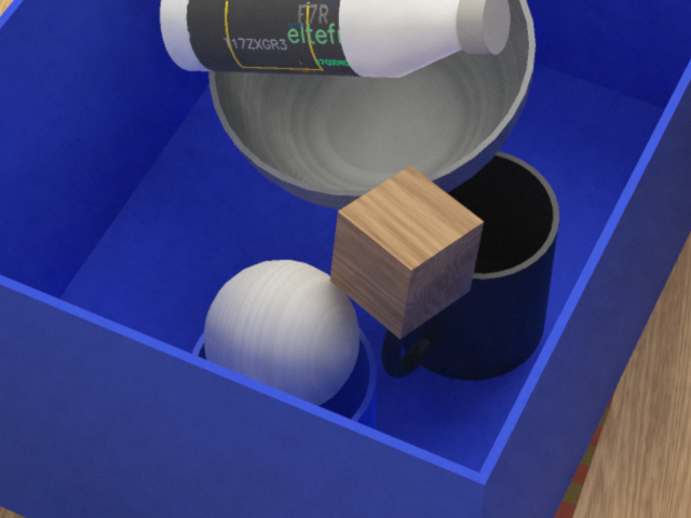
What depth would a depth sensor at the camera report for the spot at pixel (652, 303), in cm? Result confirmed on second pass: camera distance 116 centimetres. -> The depth is 116 centimeters.
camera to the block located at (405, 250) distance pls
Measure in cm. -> 93.6 centimeters from the camera.
